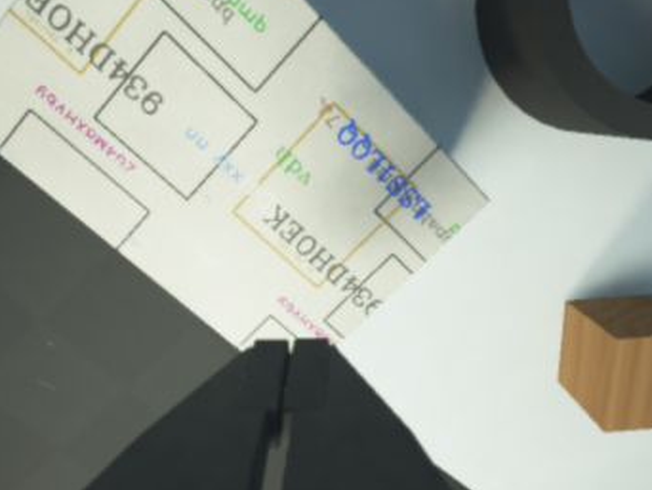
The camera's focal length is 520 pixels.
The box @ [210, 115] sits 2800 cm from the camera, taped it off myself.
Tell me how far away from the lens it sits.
2800 cm can't be right. It looks like about 14.2 cm.
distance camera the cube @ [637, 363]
~18.6 cm
